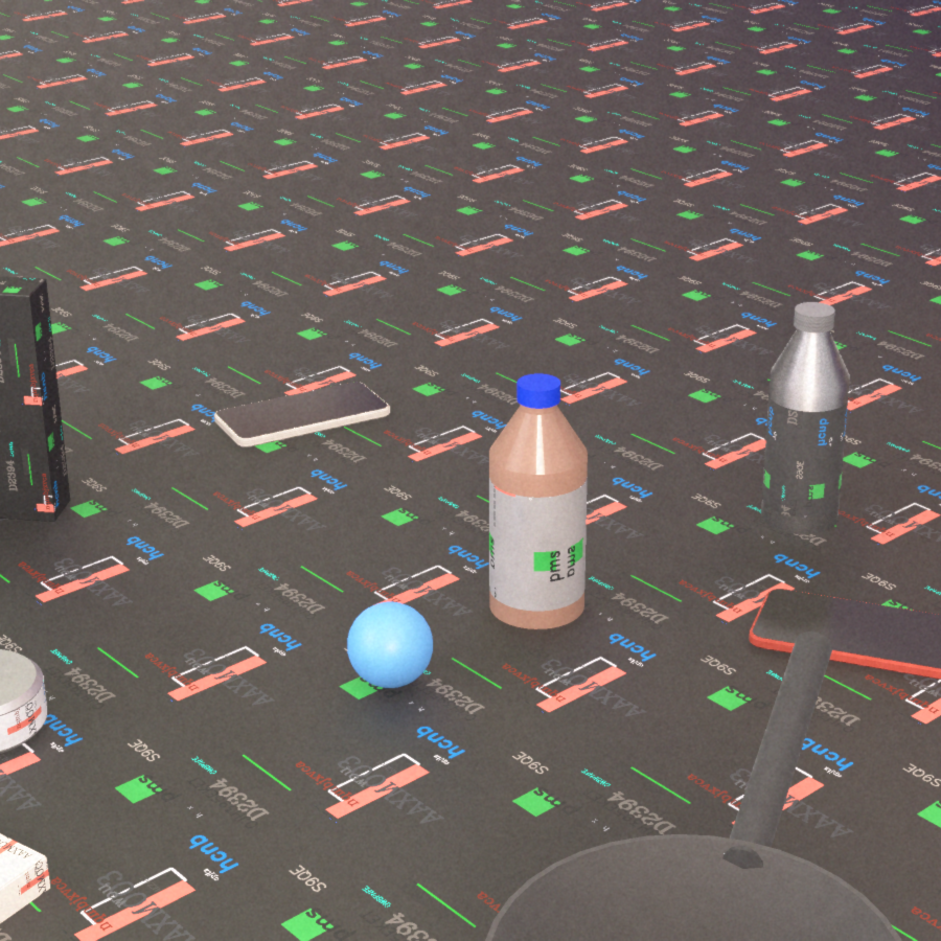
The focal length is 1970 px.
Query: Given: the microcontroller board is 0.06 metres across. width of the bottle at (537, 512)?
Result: 0.07 metres.
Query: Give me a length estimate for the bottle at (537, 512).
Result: 0.18 metres.
